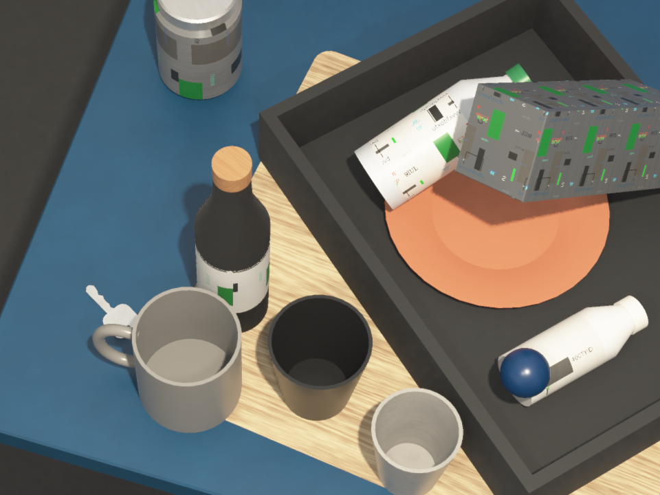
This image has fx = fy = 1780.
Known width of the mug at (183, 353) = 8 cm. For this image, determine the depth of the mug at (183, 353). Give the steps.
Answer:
True size ≈ 8.0 cm (your figure)
Opposite edges: (139, 391), (235, 314)
Size in pixels = √((235 - 139)² + (391 - 314)²) = 123 px
Depth = focal length × true size / size in pixels = 1780 × 8.0 / 123 = 115.8 cm
